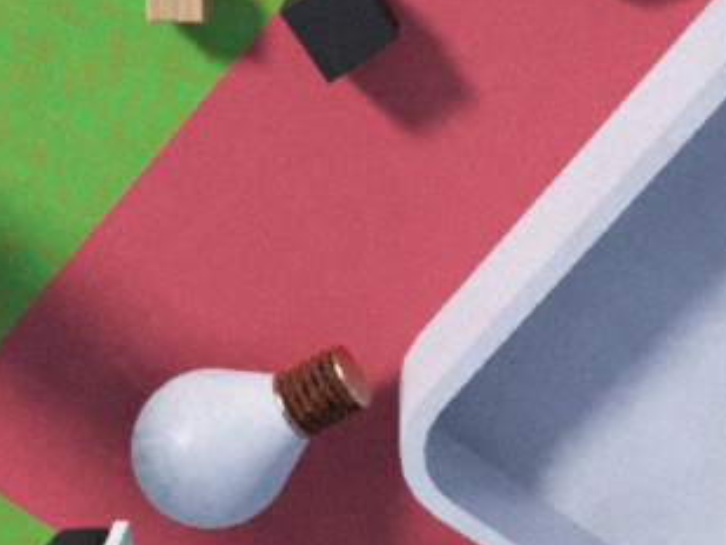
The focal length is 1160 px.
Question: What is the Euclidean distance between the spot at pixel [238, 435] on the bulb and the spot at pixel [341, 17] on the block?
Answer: 14.3 centimeters

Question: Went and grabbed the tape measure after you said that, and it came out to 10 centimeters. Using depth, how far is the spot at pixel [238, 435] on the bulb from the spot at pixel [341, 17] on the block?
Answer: 10 centimeters

